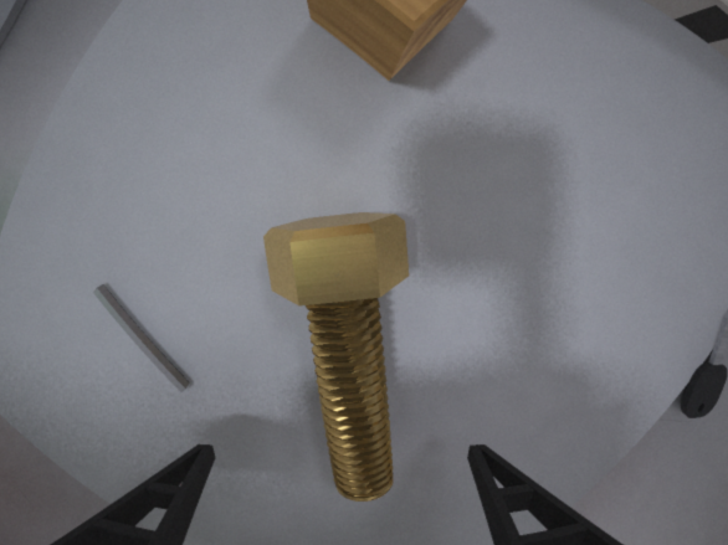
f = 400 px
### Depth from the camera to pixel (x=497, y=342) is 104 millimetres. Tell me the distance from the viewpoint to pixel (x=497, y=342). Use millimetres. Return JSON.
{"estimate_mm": 104}

